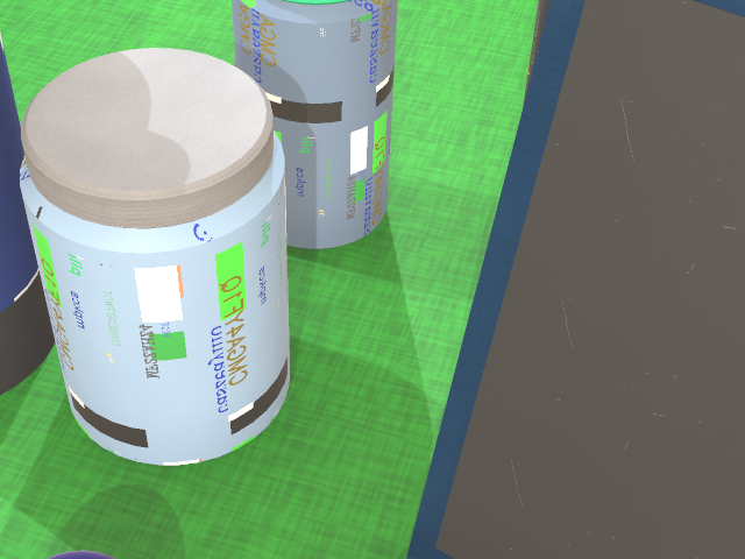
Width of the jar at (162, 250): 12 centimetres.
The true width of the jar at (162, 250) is 12 centimetres.
